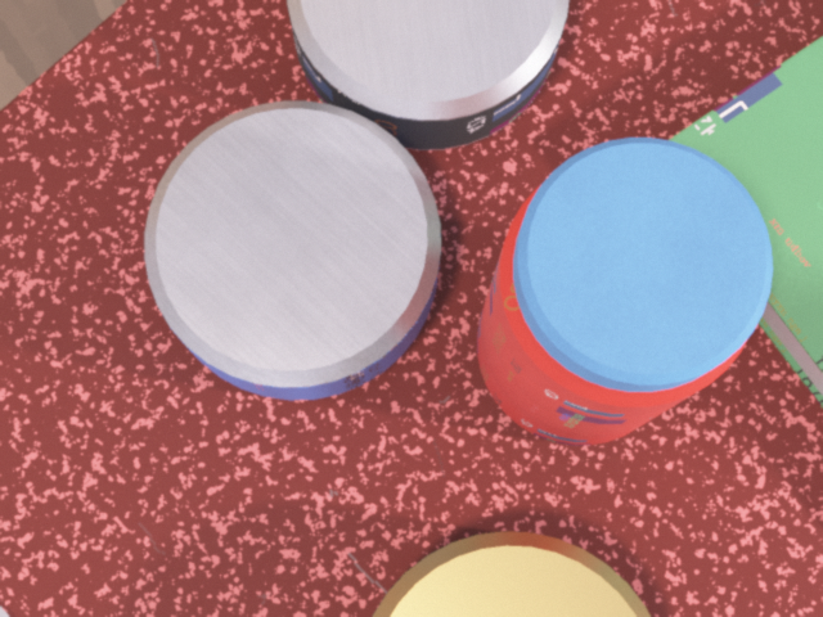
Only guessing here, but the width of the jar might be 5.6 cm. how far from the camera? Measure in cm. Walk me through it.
Physical size ≈ 6.0 cm
Edges: (526, 202), (708, 383)
Apparent size = √((708 − 526)² + (383 − 202)²) = 257 px
Focal length ≈ 1250 px
Distance from the camera = focal length × physical size ÷ apparent size = 1250 × 6.0 ÷ 257 = 29.2 cm
